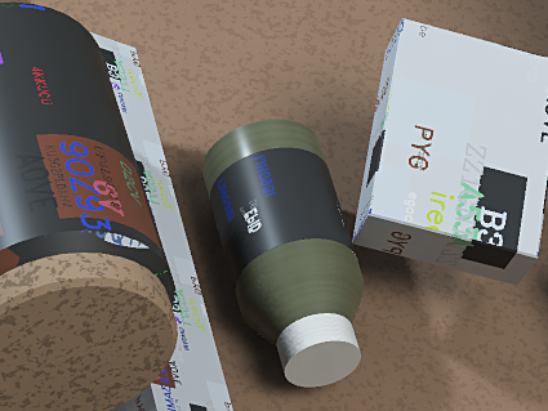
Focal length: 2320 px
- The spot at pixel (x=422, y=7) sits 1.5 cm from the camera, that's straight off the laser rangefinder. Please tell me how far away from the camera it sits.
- It looks closer to 105 cm, so I'd double-check that 1.5 cm.
